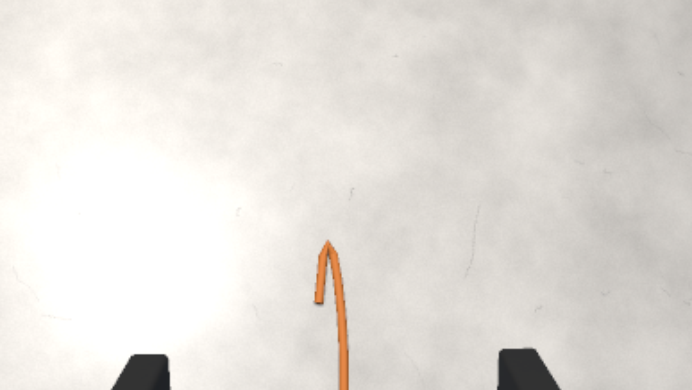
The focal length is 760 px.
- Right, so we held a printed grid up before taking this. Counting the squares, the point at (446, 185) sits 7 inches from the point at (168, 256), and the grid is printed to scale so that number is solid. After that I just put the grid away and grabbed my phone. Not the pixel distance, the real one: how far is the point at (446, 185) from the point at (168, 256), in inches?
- 7 inches
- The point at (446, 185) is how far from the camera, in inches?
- 19.1 inches
